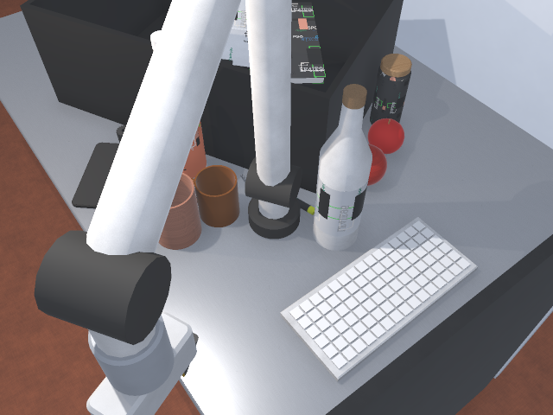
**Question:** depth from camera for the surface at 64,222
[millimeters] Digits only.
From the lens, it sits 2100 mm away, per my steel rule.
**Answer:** 2100

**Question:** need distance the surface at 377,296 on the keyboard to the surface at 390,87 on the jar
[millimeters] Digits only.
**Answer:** 407

